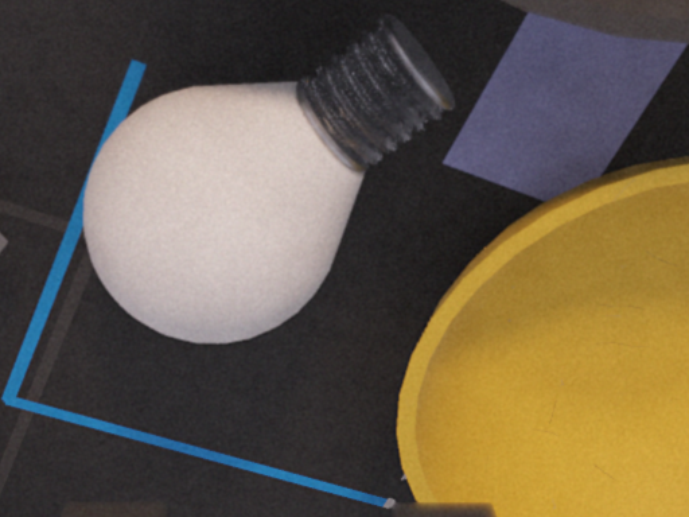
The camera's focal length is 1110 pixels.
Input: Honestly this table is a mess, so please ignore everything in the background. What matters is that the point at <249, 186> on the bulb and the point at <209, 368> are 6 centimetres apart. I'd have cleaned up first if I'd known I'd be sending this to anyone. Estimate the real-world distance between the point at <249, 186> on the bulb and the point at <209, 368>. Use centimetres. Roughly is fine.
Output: It comes to 6 centimetres.
